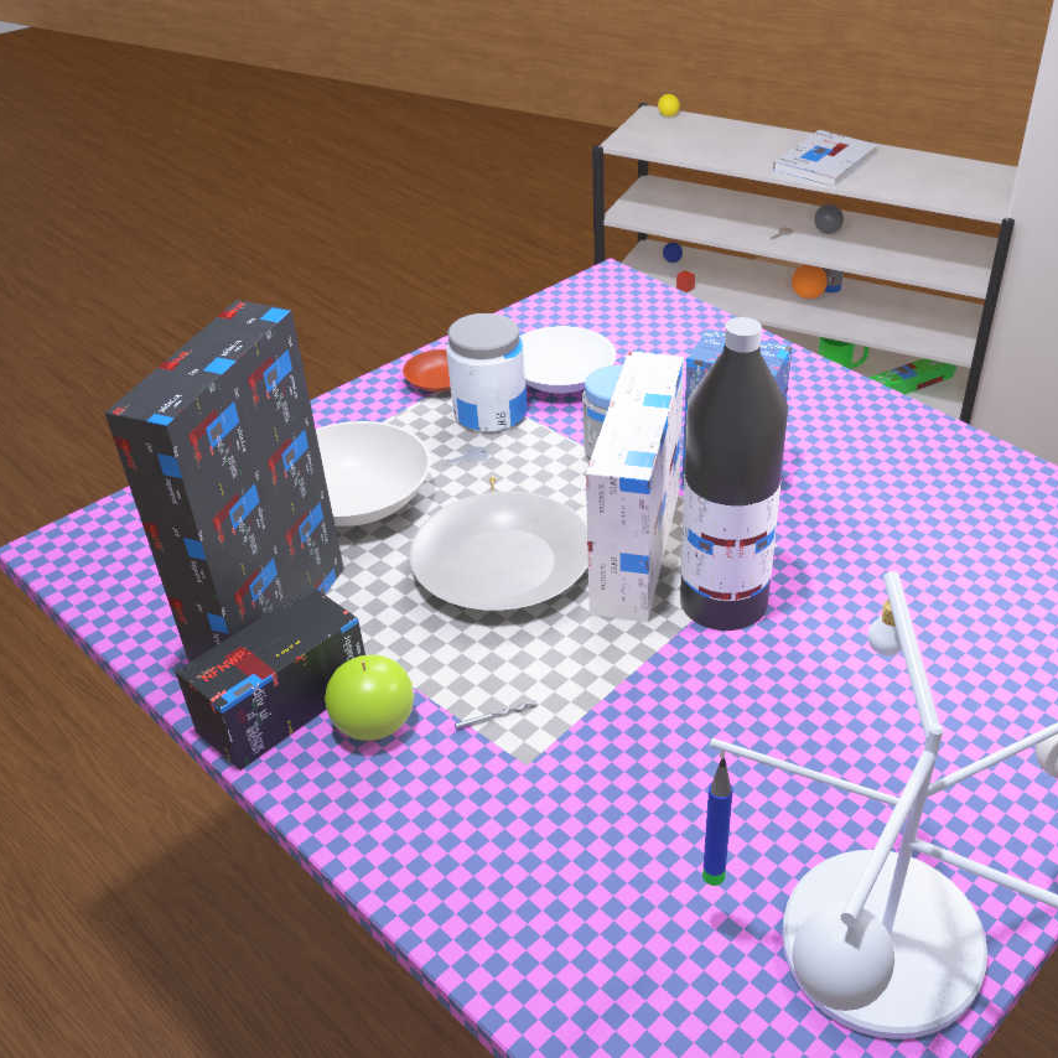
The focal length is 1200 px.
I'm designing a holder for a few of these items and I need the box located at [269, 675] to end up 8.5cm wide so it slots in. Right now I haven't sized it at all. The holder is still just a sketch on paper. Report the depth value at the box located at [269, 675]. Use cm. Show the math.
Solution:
Actual size ≈ 9.8 cm
Edges: (245, 627), (308, 721)
Size in the image = √((308 − 245)² + (721 − 627)²) = 113 px
Distance from the camera = focal length × actual size / size in the image = 1200 × 9.8 / 113 = 104.1 cm
